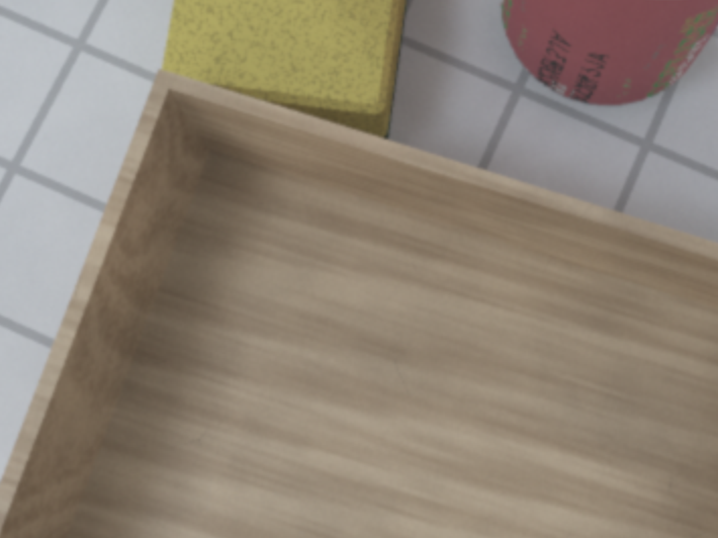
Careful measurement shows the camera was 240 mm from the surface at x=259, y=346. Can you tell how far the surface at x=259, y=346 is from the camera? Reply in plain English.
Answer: Depth: 240 mm.
